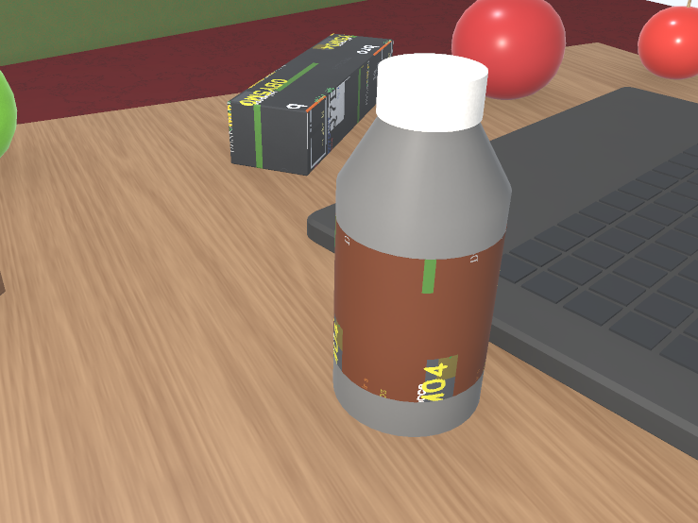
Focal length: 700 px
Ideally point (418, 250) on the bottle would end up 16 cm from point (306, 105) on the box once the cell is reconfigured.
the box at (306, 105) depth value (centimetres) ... 39
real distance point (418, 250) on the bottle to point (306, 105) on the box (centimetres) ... 22
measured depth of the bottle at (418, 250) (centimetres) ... 19
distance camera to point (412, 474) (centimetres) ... 21
